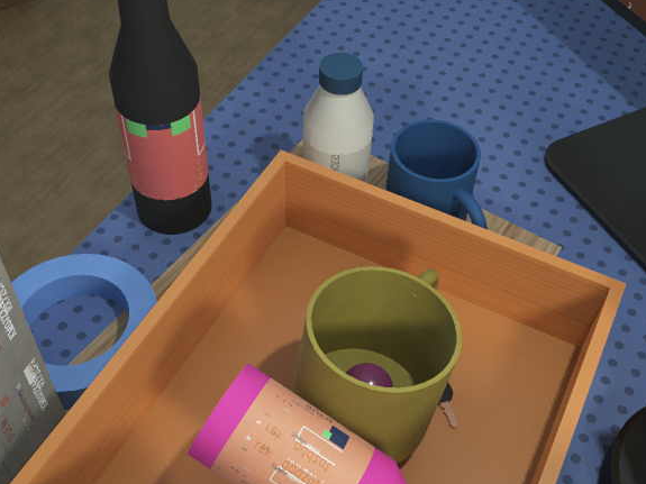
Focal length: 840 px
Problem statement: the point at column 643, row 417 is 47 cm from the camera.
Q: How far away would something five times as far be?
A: 235 cm
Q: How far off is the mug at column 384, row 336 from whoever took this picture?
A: 49.1 cm
